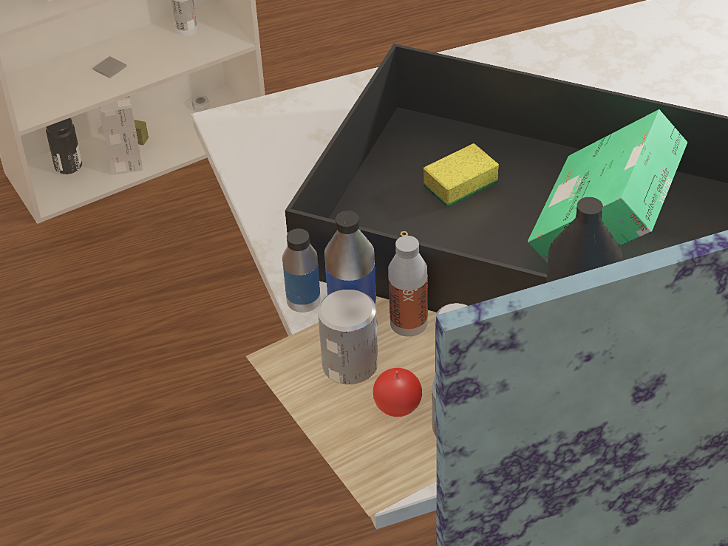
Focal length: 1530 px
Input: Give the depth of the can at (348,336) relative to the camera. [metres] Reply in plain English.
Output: 1.92 m, roughly.
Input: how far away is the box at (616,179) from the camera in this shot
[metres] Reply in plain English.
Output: Around 2.04 m.
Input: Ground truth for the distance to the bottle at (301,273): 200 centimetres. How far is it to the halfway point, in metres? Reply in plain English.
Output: It works out to 1 m.
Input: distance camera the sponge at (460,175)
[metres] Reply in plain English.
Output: It's 2.18 m away.
